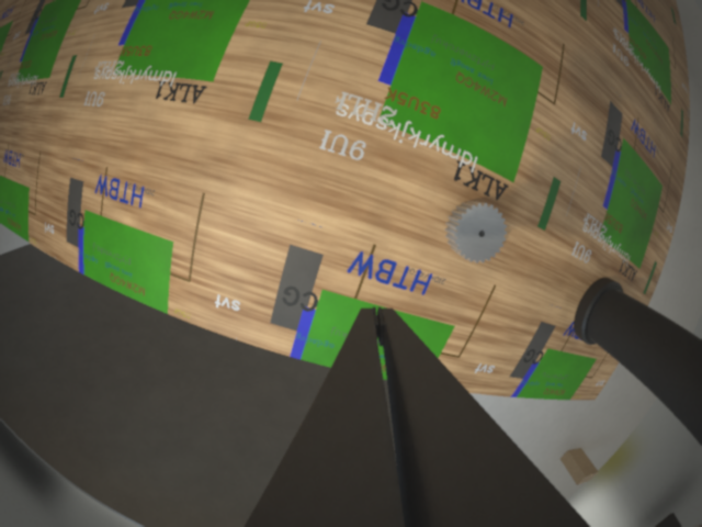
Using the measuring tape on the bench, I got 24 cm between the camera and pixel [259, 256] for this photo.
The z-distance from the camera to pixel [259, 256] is 24 cm.
